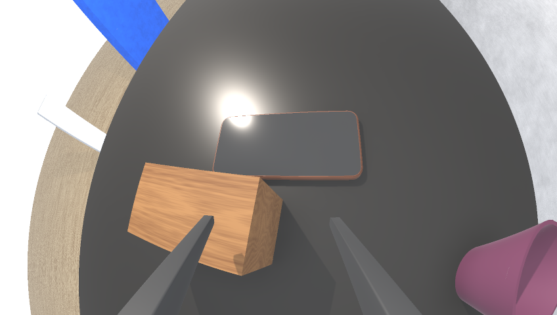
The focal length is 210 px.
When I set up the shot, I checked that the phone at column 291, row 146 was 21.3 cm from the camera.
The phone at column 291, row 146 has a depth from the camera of 21.3 cm.
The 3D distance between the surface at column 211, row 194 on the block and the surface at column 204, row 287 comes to 12.4 cm.
